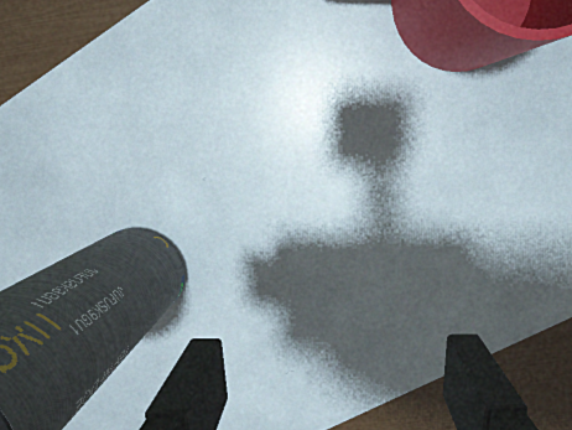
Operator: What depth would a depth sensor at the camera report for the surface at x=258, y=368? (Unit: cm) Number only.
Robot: 25.1
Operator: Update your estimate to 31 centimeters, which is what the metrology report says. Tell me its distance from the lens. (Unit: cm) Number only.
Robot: 31
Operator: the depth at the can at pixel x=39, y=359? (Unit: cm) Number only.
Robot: 16
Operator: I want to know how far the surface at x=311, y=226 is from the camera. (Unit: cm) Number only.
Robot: 27.6
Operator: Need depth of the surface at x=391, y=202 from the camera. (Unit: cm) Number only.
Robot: 26.5
